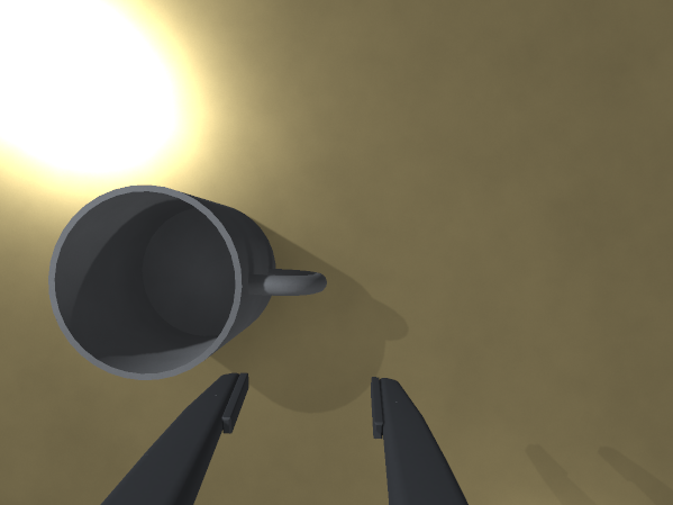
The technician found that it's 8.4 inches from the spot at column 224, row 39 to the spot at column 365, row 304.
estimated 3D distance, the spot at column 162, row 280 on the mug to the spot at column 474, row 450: 10 inches
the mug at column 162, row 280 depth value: 12.2 inches
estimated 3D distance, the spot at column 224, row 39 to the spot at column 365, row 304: 8.4 inches
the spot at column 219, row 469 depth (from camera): 12.4 inches
